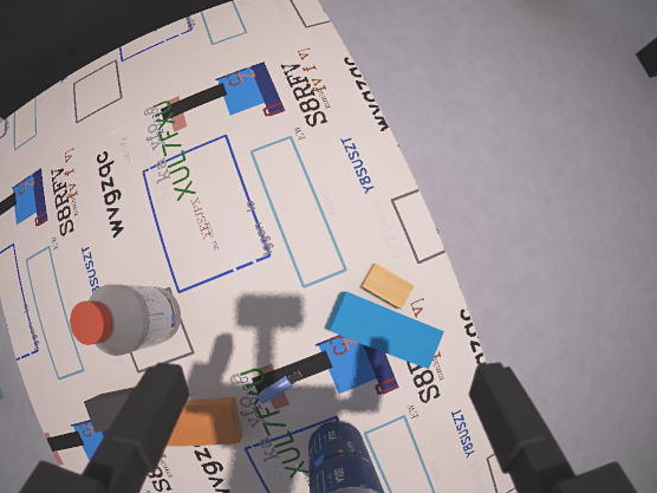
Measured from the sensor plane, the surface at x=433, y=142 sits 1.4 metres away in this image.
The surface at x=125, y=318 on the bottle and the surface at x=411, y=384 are 0.29 metres apart.
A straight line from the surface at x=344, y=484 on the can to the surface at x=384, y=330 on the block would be 0.14 metres long.
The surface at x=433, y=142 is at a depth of 1.4 metres.
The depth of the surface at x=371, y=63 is 1.44 metres.
